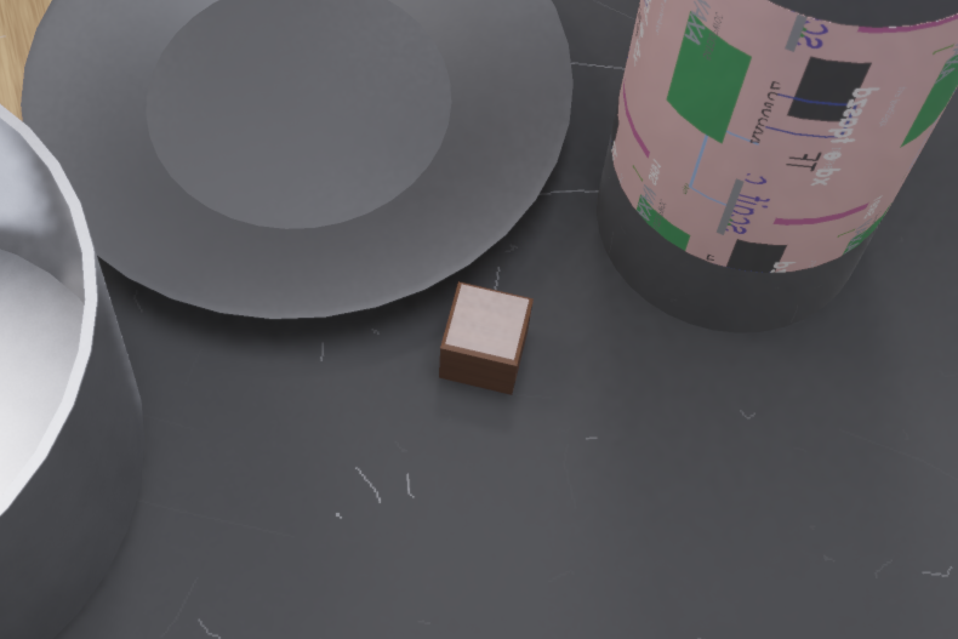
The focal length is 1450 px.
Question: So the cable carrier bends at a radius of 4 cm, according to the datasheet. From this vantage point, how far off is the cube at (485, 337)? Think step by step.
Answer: Real span ~ 2.4 cm
Opposite edges: (445, 328), (523, 347)
Apparent span = sqrt((523 - 445)**2 + (347 - 328)**2) = 80 px
Depth = focal length * real span / apparent span = 1450 * 2.4 / 80 = 43.5 cm
